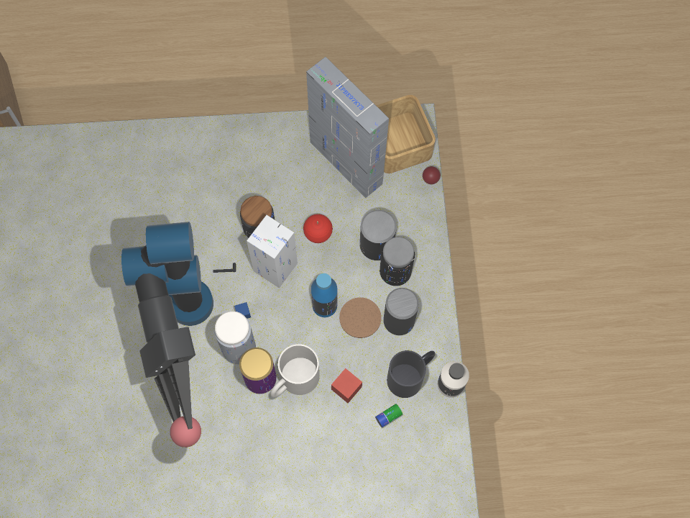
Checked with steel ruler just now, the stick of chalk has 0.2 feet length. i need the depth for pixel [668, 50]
11.3 feet
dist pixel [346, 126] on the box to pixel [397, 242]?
0.8 feet
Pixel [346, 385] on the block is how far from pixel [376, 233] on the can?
1 foot
